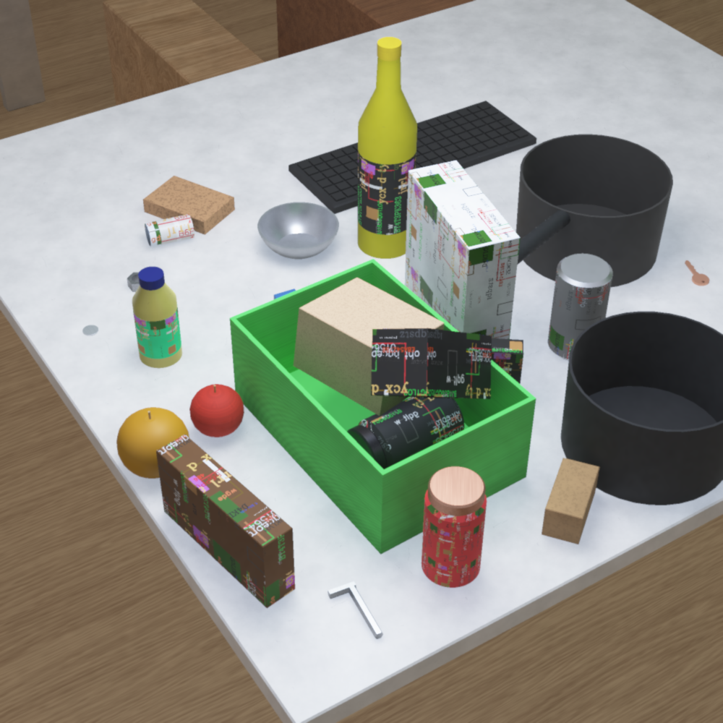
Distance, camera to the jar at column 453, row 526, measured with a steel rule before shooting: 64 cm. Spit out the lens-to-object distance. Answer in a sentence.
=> The camera is 64 cm from the jar at column 453, row 526.
